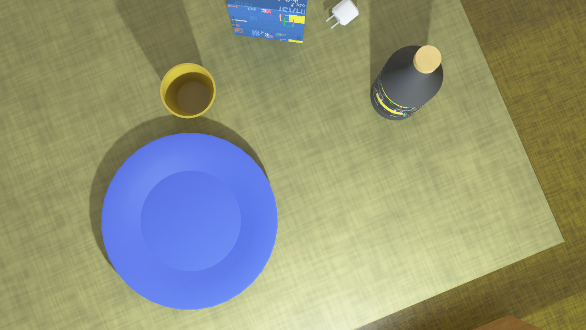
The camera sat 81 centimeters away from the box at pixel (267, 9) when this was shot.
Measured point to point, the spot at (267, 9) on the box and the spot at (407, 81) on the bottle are 14.7 centimeters apart.
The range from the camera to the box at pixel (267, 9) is 81 centimeters.
